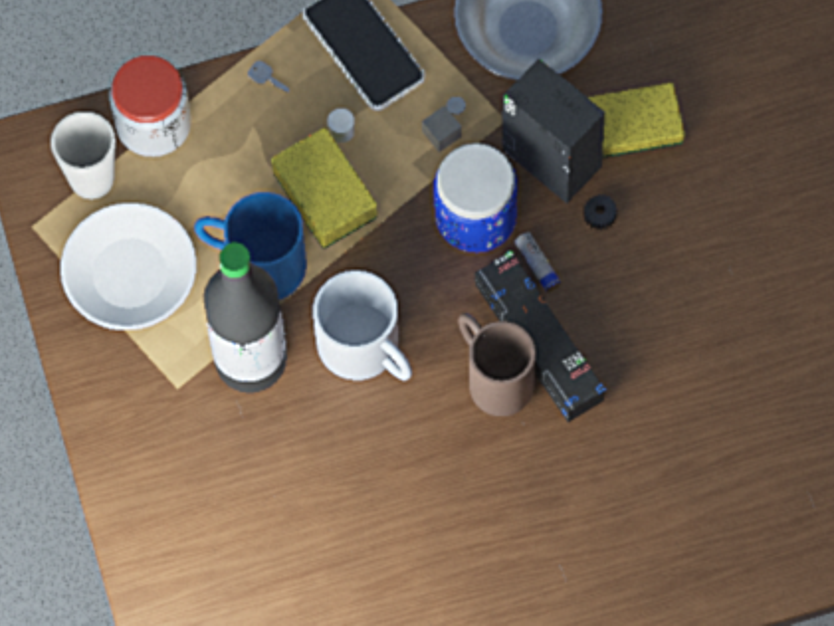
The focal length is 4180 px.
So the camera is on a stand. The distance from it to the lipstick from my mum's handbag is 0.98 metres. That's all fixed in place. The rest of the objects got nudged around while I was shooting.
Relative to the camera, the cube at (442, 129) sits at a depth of 4.46 metres.
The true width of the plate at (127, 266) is 0.14 metres.
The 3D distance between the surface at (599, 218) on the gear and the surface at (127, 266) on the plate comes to 0.5 metres.
